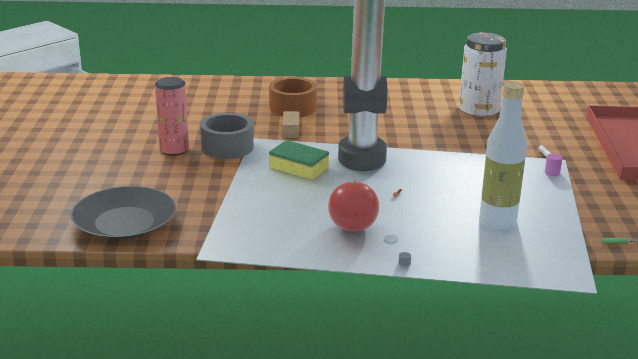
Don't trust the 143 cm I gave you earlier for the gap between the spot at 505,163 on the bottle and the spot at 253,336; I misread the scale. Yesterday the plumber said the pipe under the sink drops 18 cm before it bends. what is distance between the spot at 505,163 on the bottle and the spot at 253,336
Approx. 105 cm
